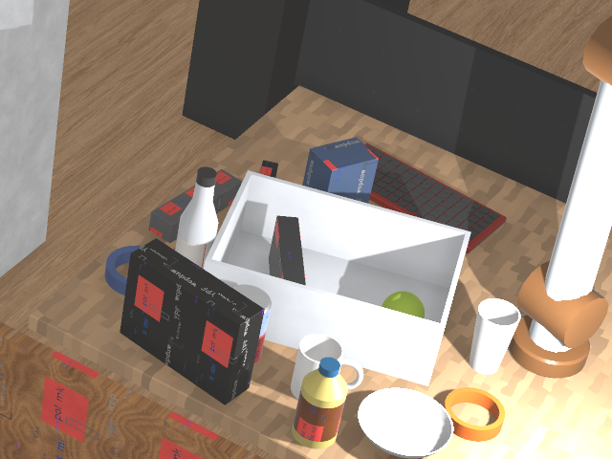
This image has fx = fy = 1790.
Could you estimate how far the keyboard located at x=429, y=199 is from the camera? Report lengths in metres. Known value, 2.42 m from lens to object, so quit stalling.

2.42 m

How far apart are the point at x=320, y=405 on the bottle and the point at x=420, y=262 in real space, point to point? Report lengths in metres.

About 0.36 m

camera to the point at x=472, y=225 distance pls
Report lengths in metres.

About 2.39 m

